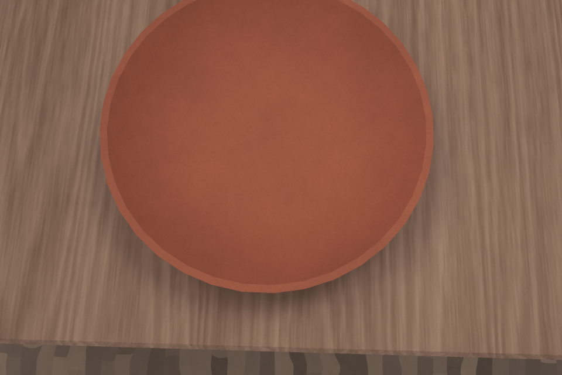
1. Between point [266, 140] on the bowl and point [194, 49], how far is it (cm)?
5.3cm.
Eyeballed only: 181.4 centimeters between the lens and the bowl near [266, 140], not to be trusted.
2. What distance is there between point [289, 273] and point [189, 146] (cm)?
7.4cm.
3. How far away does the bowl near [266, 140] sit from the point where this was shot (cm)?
24cm.
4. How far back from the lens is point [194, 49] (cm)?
24.3cm.
